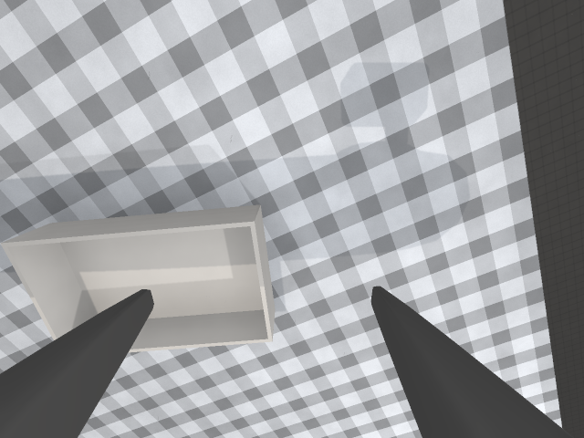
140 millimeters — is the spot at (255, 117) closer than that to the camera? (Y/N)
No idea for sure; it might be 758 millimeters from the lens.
N
